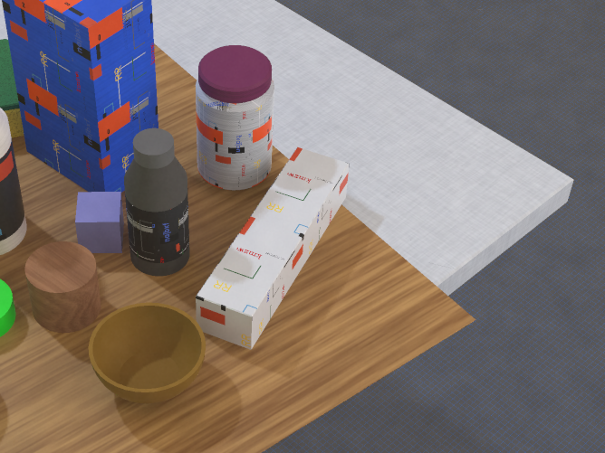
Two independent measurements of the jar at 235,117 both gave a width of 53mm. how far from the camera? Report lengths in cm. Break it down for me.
Physical span: about 5.3 cm (given)
Edges: (196, 117), (273, 117)
Span in pixels = 273 - 196 = 77 px
Focal length: about 1230 px
Distance = focal length * physical span / span in pixels = 1230 * 5.3 / 77 = 84.7 cm
